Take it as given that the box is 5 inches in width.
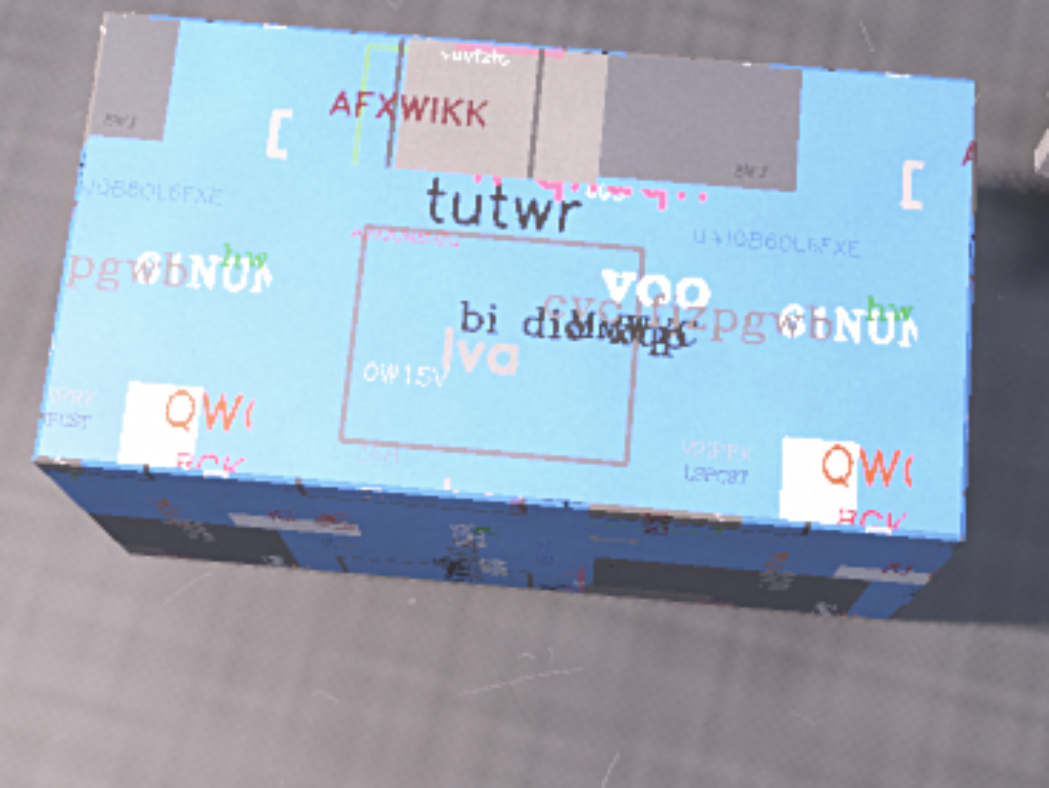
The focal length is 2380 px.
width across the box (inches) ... 5
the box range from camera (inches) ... 13
